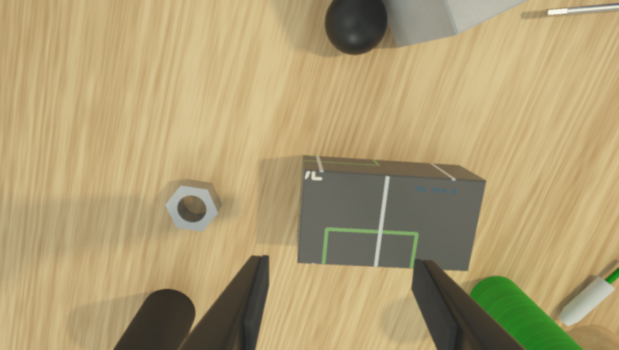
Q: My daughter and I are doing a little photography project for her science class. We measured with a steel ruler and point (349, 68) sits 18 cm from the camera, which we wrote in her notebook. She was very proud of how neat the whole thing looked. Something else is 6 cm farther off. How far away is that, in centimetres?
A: 24
